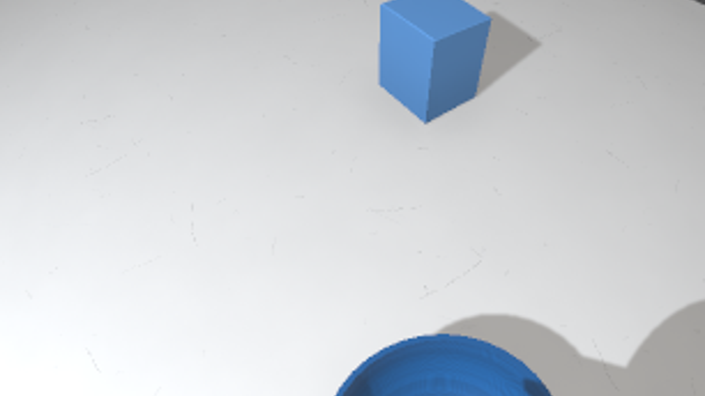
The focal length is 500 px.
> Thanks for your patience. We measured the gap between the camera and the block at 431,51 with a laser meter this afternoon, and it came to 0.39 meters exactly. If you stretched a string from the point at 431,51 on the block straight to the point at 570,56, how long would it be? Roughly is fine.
0.23 meters.
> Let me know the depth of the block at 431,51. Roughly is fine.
0.39 meters.
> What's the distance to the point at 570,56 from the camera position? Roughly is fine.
0.52 meters.
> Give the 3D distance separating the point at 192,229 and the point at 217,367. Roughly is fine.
0.12 meters.
